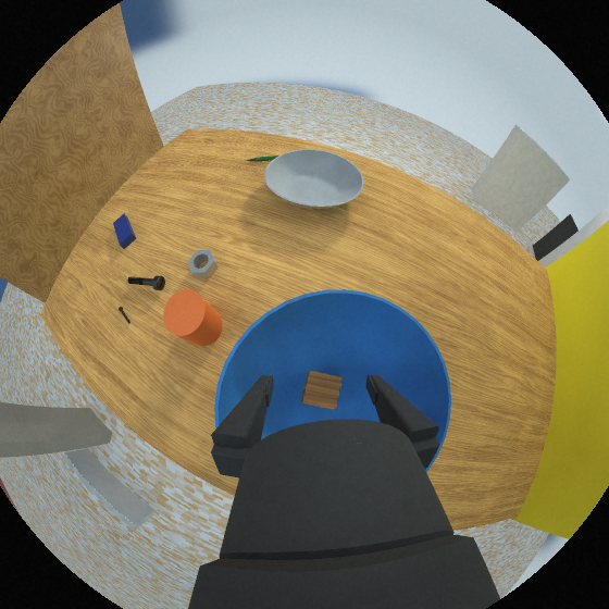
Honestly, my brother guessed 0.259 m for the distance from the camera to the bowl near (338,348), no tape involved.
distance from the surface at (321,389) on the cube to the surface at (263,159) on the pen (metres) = 0.38
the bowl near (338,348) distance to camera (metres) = 0.222
